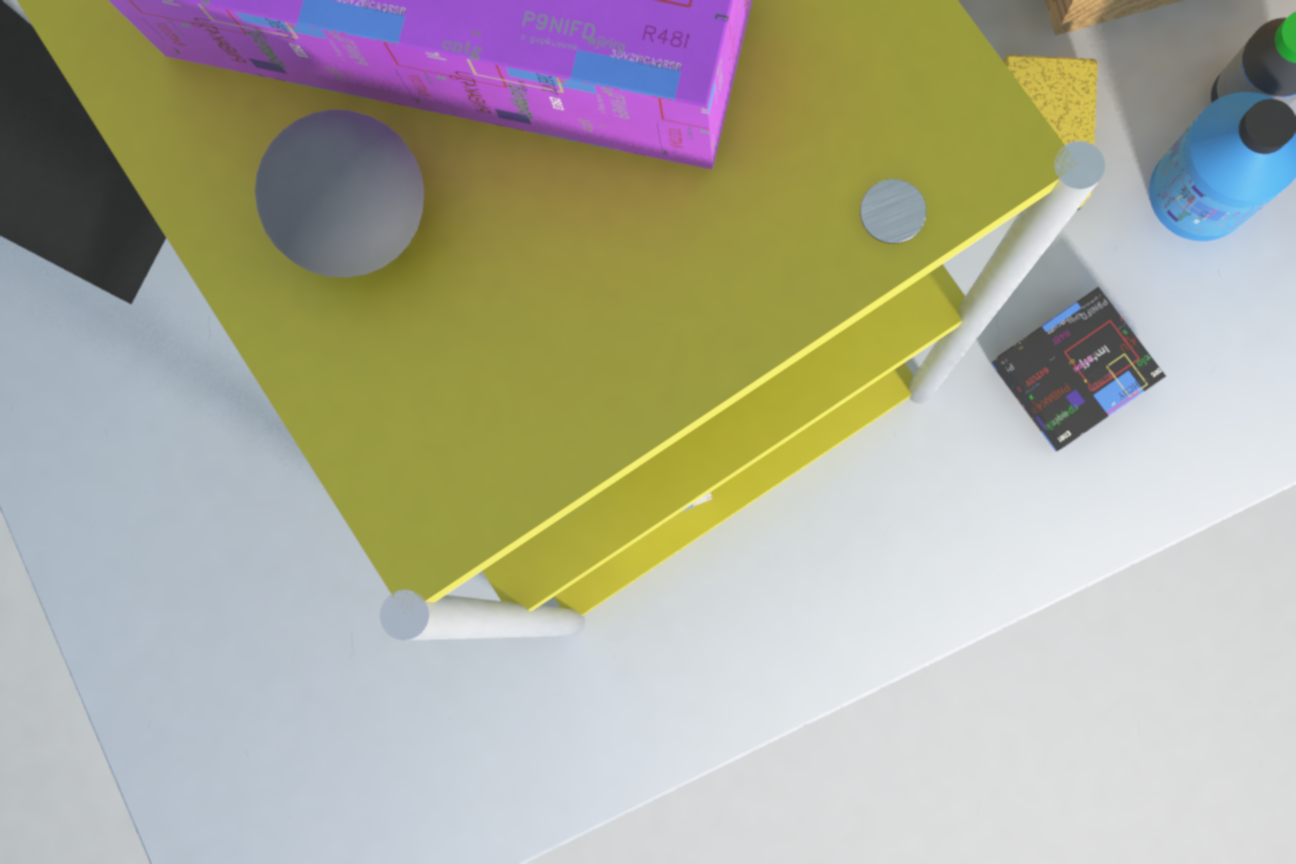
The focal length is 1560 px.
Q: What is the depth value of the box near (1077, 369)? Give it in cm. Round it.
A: 103
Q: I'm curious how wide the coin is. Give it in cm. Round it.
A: 2
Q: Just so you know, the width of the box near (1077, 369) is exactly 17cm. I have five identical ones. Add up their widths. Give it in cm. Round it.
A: 85
